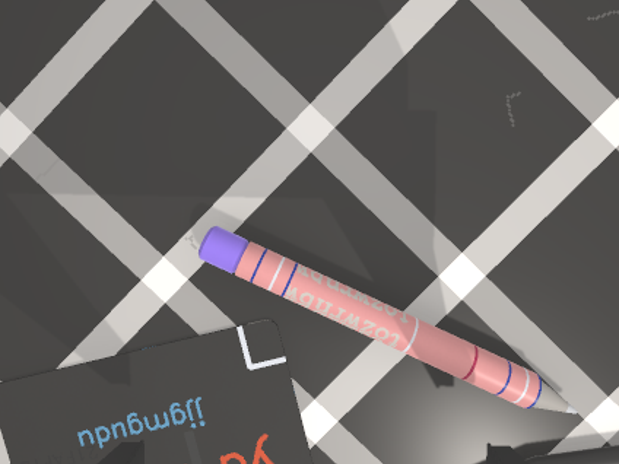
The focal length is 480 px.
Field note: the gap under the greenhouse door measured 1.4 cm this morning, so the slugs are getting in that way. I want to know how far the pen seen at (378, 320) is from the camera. 12.8 cm
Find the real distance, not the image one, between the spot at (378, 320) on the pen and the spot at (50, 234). 9.5 cm
